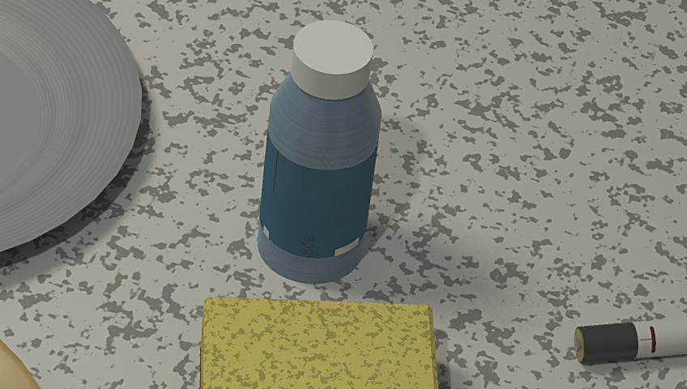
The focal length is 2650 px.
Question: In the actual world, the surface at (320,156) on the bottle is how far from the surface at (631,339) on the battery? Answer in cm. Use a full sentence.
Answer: The distance from the surface at (320,156) on the bottle to the surface at (631,339) on the battery is 14.2 centimetres.

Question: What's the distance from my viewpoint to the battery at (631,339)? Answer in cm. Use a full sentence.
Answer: Measured from the camera, the battery at (631,339) is 103.1 centimetres away.

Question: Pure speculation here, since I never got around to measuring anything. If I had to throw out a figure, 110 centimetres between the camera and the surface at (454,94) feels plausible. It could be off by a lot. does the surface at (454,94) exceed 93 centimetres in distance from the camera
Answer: yep

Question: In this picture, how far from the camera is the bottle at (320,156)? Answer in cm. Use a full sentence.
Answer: The distance between the lens and the bottle at (320,156) is 100.4 centimetres.

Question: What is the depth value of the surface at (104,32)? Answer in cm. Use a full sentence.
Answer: The camera sees the surface at (104,32) at a depth of 112.4 centimetres.

